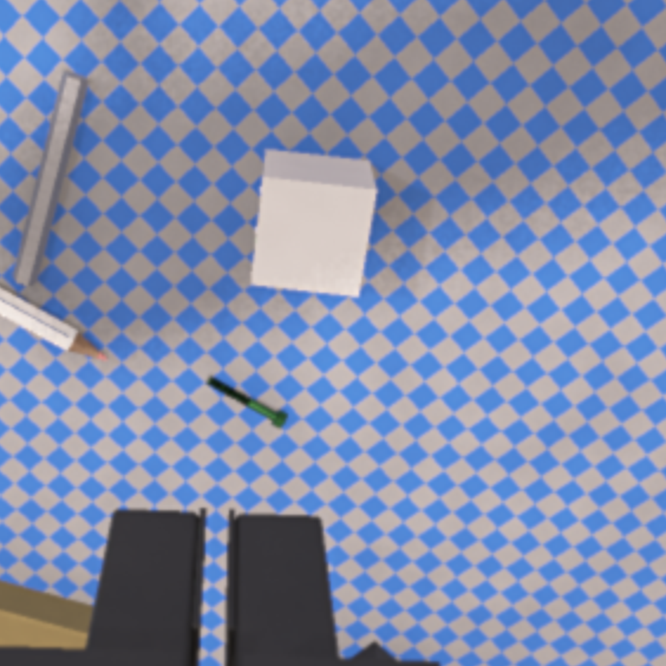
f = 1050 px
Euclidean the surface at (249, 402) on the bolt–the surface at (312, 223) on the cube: 8.5 centimeters
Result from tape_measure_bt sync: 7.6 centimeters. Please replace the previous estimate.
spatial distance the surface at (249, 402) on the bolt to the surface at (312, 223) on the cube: 7.6 centimeters
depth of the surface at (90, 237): 32.7 centimeters
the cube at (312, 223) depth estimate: 29.6 centimeters
